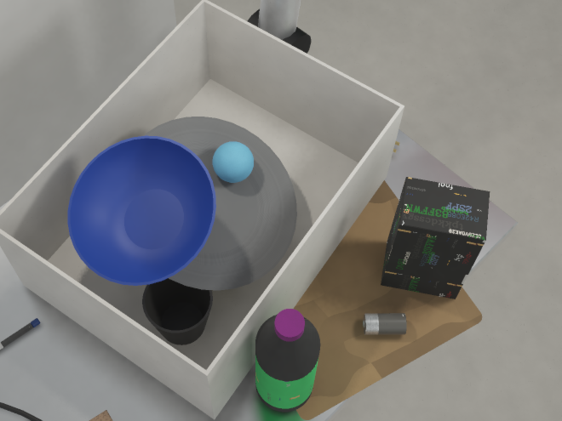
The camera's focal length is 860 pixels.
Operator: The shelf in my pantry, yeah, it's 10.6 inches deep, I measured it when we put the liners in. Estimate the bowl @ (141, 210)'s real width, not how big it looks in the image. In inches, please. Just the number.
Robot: 6.5
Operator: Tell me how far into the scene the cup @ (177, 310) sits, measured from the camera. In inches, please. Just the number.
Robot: 42
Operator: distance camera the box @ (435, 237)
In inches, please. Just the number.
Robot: 37.7
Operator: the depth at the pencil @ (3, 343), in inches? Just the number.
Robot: 41
